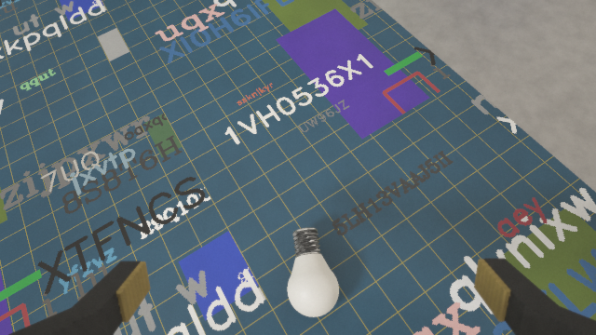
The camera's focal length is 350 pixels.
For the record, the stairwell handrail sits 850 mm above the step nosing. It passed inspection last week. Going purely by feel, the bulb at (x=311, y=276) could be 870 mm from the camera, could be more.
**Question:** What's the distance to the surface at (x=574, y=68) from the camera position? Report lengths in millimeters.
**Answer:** 1148

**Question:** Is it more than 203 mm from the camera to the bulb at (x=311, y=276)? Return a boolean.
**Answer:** false

